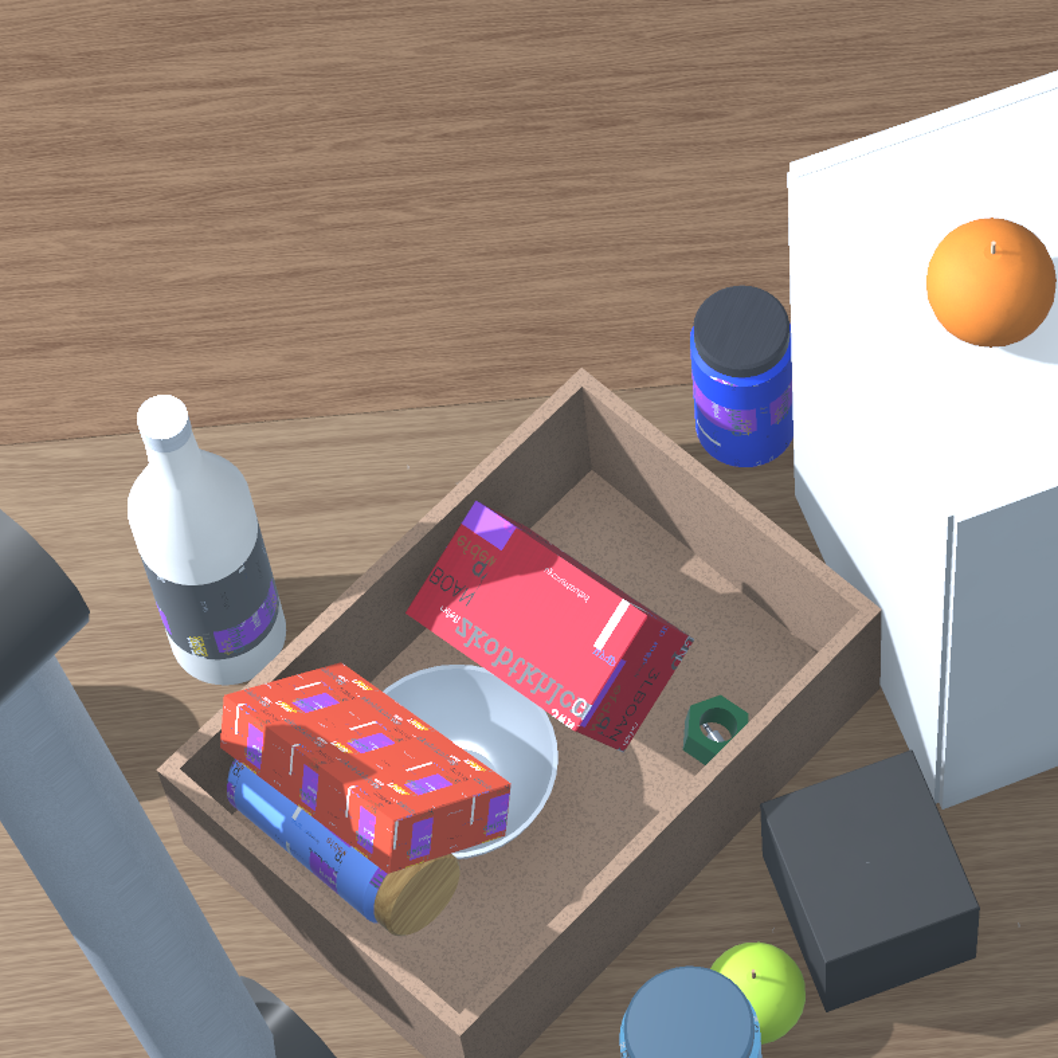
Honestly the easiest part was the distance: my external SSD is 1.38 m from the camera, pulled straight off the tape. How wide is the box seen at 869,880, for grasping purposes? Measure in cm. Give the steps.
Distance from the camera ≈ 262.5 cm
Opposite edges: (785, 911), (953, 849)
Apparent size = √((953 - 785)² + (911 - 849)²) = 179 px
Focal length ≈ 4220 px
Real size = distance from the camera × apparent size / focal length = 262.5 × 179 / 4220 = 11.1 cm
